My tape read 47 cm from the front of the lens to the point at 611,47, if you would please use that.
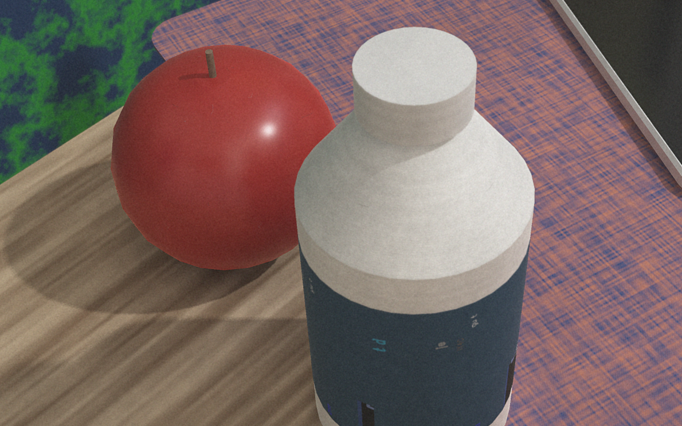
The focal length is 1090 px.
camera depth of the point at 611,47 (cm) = 47
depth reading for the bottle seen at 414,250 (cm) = 26.9
